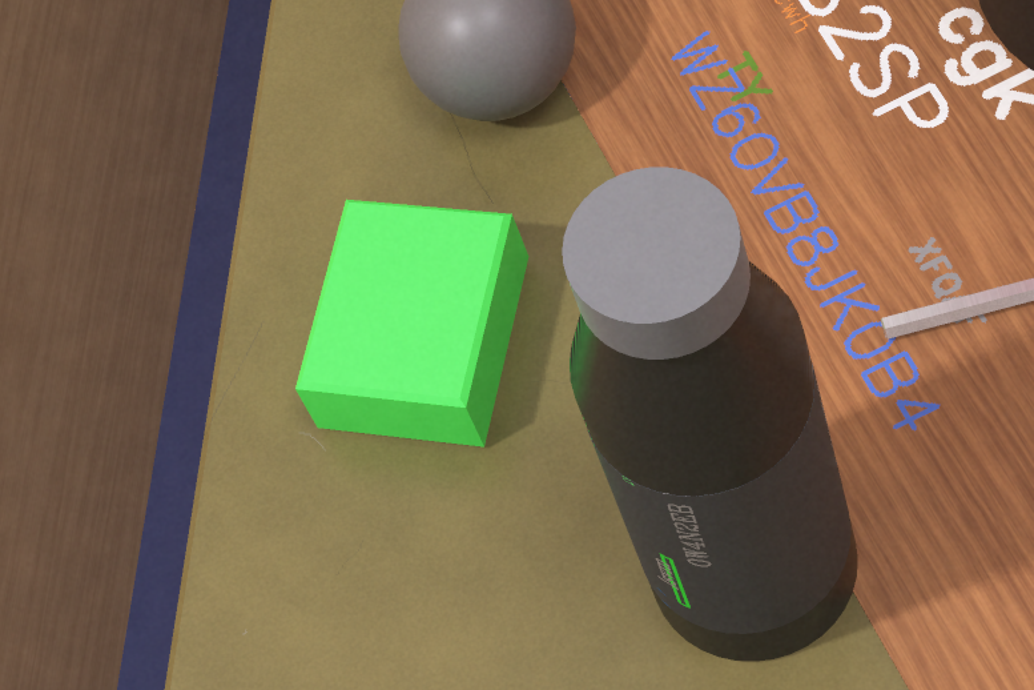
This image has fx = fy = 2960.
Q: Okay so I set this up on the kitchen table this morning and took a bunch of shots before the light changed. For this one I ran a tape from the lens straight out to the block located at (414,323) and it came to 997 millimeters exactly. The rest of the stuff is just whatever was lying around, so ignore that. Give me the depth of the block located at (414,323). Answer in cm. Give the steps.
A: Depth = 99.7 cm (given)
There's nothing to calculate: the depth is 99.7 cm.
